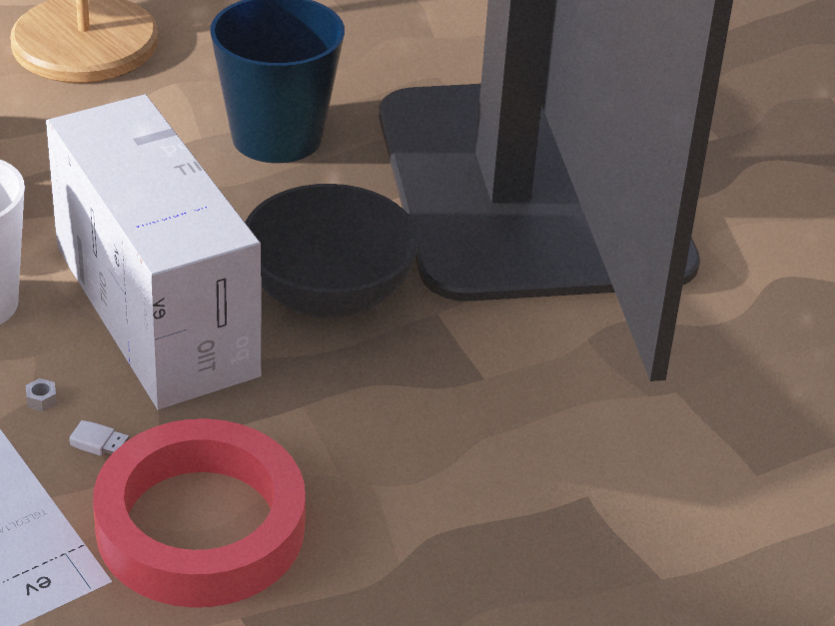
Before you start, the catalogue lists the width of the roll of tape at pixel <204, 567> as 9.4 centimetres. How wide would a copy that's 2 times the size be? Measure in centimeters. 18.8 centimetres.
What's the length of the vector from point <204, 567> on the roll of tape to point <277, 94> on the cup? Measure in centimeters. About 32.2 centimetres.
